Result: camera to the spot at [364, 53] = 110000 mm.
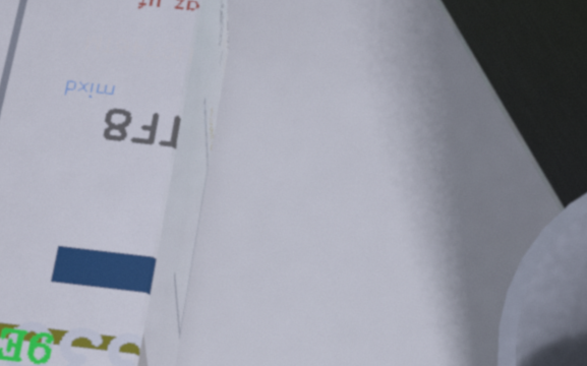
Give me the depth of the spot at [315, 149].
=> 466 mm
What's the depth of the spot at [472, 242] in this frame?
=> 454 mm
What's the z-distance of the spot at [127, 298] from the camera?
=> 367 mm
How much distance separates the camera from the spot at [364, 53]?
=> About 481 mm, going by the photo. Is 110000 mm a typo?
